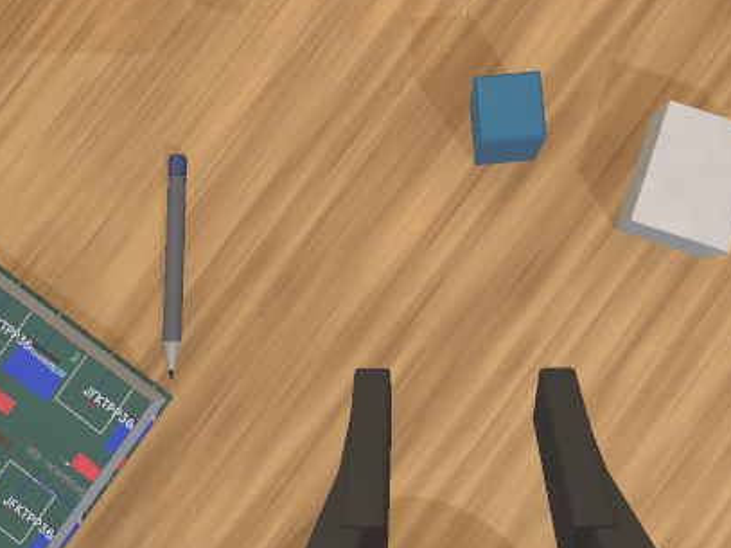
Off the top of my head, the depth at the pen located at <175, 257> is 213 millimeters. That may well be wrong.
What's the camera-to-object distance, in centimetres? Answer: 29.3 centimetres
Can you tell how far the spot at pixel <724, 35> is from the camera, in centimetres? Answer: 28.1 centimetres
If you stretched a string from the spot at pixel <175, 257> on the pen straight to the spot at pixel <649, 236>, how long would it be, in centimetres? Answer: 19 centimetres
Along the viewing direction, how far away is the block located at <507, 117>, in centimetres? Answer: 25 centimetres
